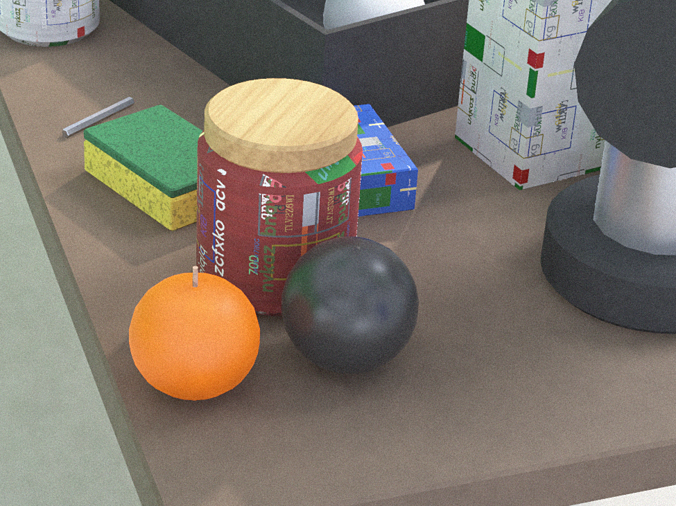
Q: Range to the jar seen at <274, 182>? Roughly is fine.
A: 0.82 m
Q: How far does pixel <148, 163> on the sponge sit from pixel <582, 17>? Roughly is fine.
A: 0.26 m
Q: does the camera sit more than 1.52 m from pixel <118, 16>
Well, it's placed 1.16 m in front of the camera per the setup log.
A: no
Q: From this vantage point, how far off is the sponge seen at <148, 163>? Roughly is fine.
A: 0.93 m
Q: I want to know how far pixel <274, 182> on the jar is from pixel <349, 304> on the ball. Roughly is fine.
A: 0.08 m
